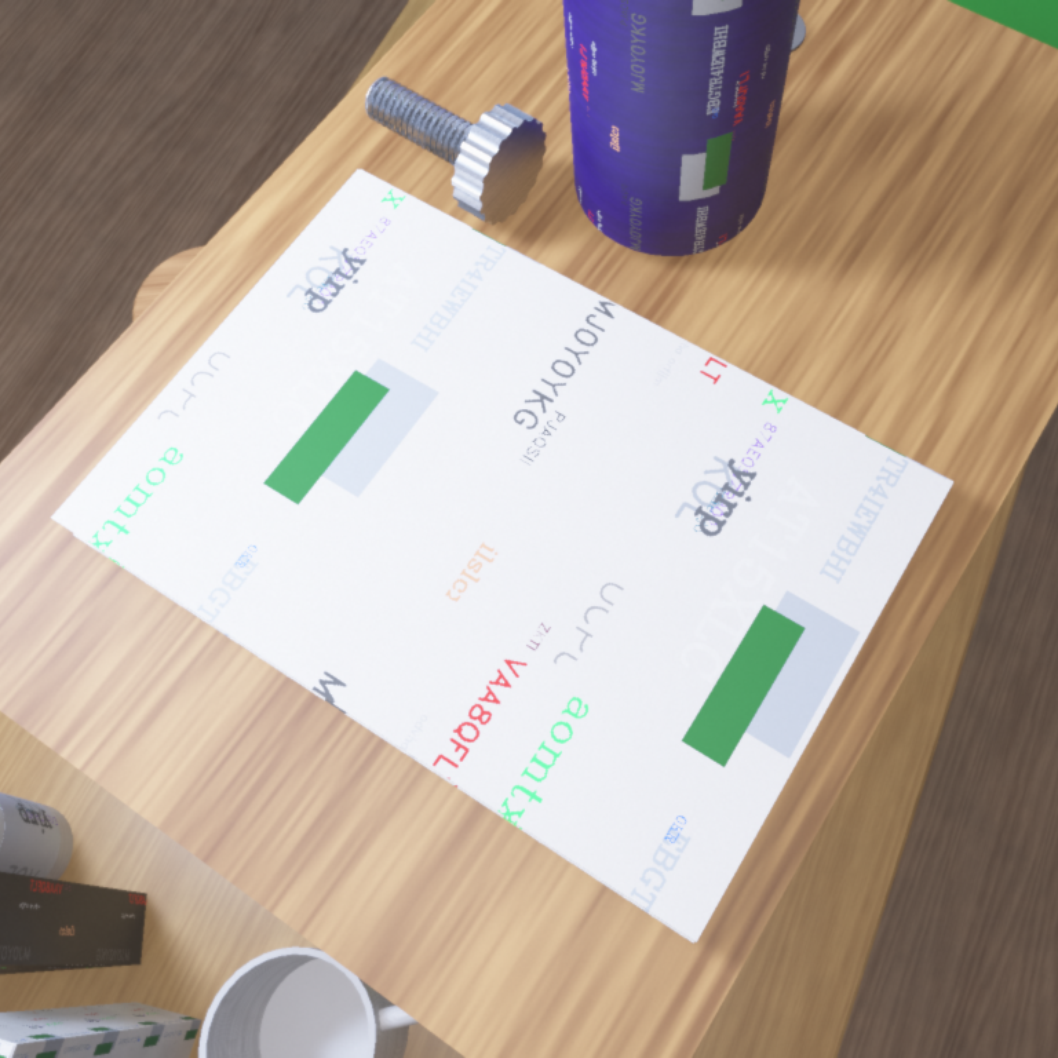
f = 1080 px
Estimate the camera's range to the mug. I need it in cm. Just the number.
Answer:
56.8
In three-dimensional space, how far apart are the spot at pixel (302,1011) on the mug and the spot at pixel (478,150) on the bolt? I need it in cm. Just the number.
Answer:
45
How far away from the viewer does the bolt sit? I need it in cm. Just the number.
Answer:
35.2
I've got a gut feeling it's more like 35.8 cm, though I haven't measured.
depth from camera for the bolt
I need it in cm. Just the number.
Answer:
35.2
